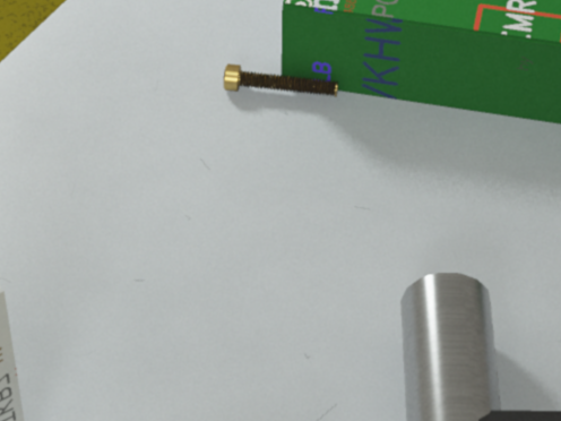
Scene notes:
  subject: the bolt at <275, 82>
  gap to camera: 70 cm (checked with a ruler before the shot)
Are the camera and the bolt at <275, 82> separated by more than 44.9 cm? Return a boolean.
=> True
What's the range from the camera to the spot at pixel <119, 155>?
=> 68.2 cm
